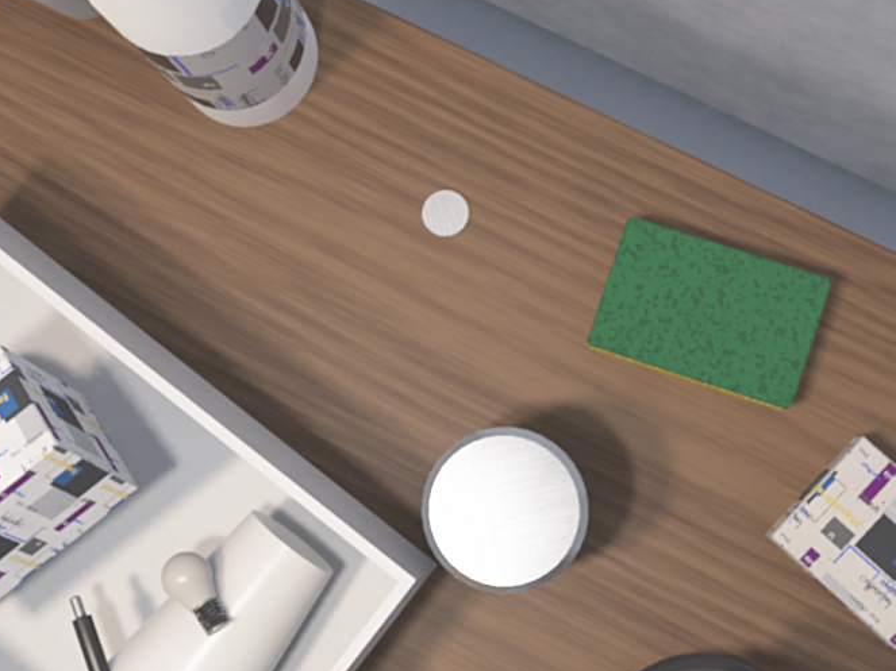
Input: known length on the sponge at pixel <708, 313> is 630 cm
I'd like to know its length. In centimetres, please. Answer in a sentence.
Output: About 10.3 cm, going by the photo. Is 630 cm a typo?
